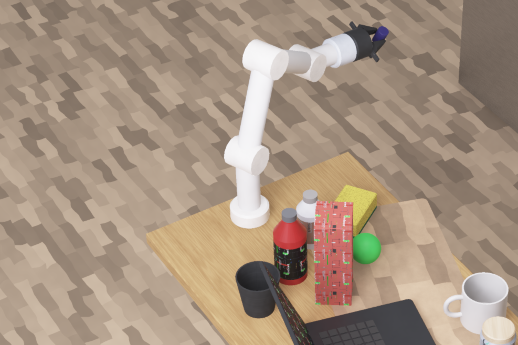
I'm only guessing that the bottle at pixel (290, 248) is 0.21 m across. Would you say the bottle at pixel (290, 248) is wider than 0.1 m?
No.

